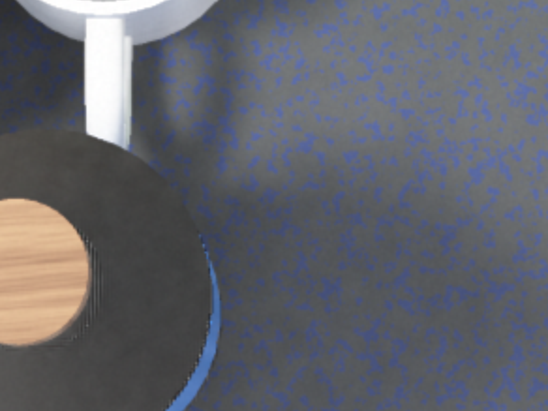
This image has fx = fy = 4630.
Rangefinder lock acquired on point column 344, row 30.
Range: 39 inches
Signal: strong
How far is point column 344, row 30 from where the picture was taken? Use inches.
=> 39 inches
